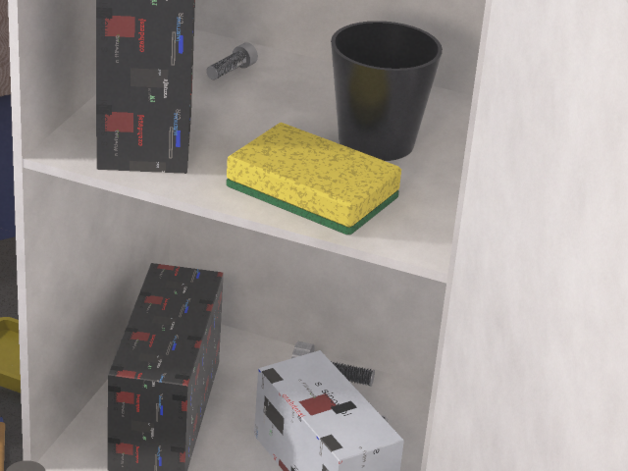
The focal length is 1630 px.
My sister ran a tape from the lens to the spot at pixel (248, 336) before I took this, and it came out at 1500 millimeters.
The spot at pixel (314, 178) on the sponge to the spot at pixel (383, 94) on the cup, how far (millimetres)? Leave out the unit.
86
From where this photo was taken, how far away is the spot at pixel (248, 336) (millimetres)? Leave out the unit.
1500
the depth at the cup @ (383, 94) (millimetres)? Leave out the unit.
1161
